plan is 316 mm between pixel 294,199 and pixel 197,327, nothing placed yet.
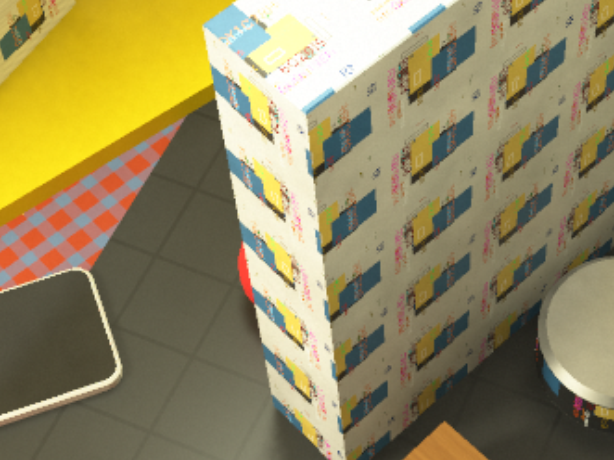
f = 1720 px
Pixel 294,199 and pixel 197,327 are 250 mm apart.
